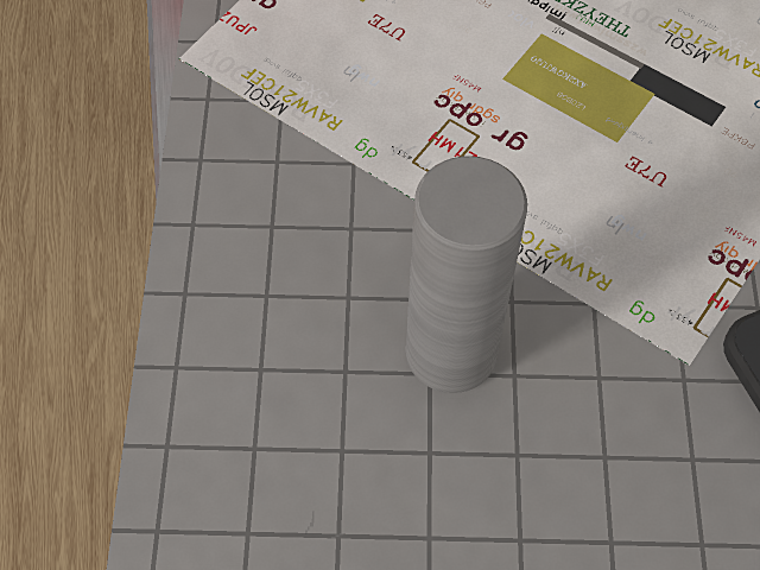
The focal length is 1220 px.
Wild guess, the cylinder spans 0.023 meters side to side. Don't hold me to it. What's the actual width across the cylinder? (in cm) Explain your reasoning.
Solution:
Depth ≈ 32.8 cm
Edge pixels: (411, 270), (512, 278)
Apparent span = √((512 - 411)² + (278 - 270)²) = 101 px
Real span = depth · apparent span / focal length = 32.8 · 101 / 1220 = 2.7 cm
